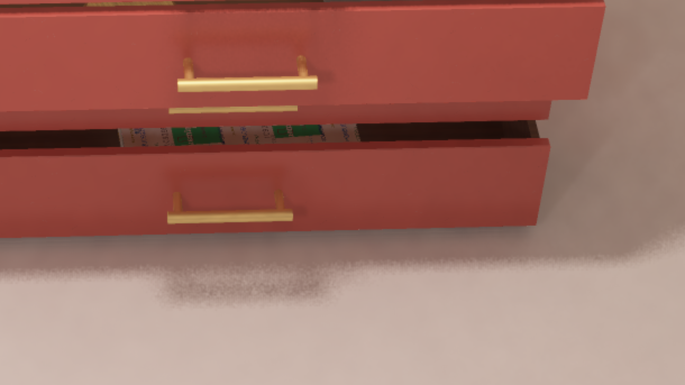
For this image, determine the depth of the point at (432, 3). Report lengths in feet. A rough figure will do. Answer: 6 ft
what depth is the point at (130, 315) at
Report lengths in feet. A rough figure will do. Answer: 7 ft
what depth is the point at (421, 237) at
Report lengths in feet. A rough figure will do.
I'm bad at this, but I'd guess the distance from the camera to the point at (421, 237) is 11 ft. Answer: 7 ft
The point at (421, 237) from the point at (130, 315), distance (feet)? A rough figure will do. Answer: 1 ft
